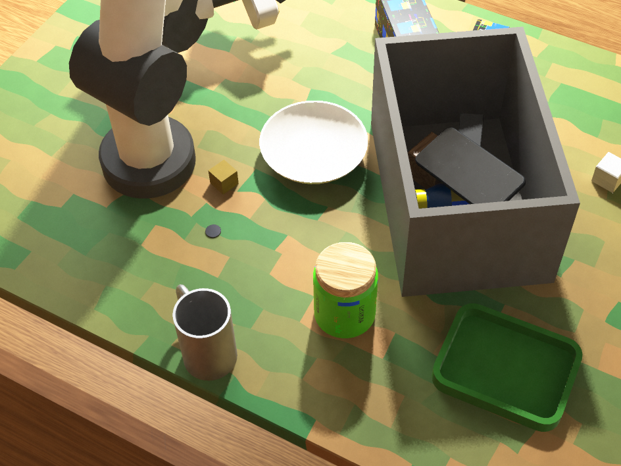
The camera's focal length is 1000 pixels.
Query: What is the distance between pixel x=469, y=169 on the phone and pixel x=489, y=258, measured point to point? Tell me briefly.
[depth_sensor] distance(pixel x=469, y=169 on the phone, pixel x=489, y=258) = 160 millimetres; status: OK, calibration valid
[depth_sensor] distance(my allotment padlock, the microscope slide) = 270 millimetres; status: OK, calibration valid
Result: Straight line: 160 millimetres.
